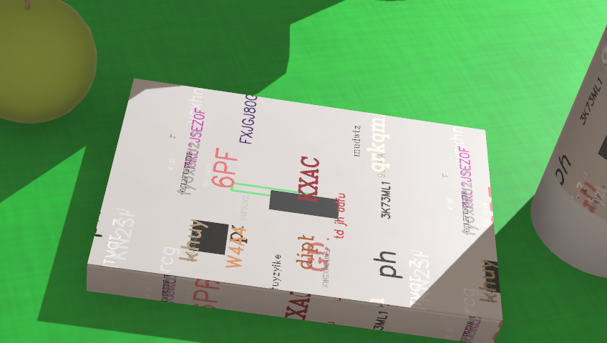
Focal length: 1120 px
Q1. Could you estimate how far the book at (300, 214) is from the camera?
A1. 56.5 centimetres.

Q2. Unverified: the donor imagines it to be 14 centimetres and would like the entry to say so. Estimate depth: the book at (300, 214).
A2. 56.5 centimetres.

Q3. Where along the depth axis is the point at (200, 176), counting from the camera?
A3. 57.3 centimetres.

